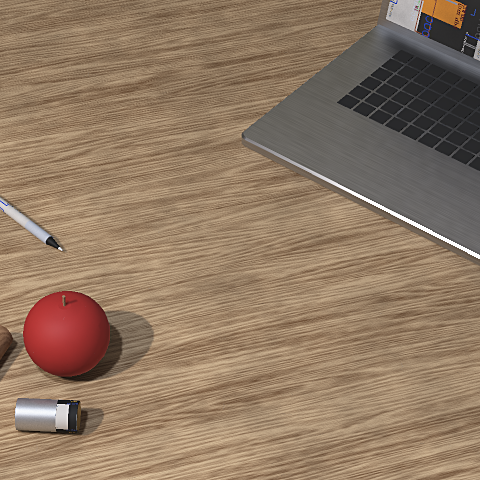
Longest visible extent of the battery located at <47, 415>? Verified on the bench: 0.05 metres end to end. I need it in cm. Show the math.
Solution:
Real size ≈ 5.0 cm (your figure)
No estimate is needed, so the answer is 5.0 cm.
